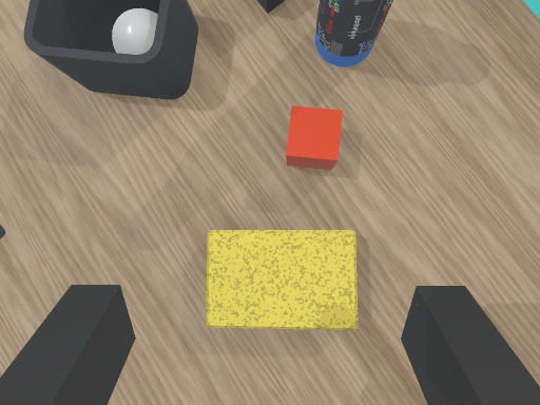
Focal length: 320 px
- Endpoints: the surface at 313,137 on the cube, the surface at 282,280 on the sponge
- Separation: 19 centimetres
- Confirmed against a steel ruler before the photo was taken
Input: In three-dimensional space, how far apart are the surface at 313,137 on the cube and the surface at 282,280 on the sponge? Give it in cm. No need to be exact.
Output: 19 centimetres.
